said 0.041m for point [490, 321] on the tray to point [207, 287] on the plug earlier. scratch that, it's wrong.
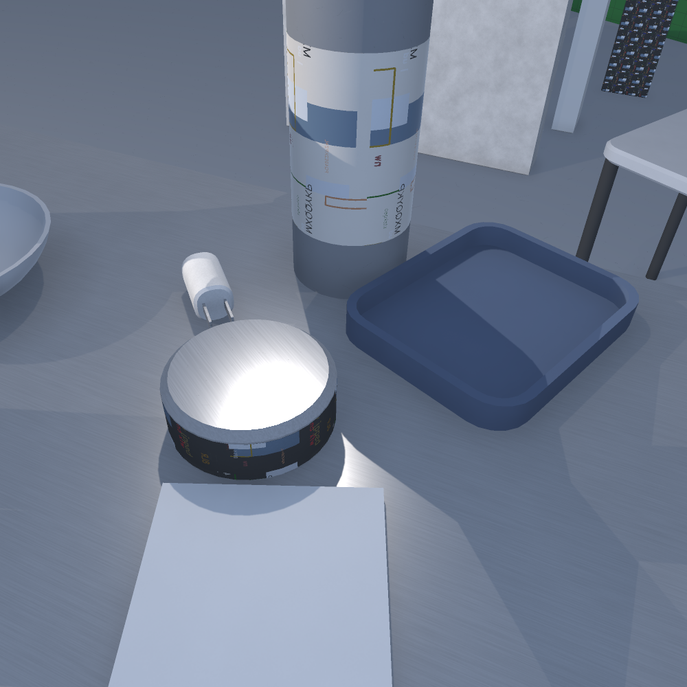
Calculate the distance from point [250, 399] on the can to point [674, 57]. approximately 3.515m
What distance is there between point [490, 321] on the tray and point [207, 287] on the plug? approximately 0.171m
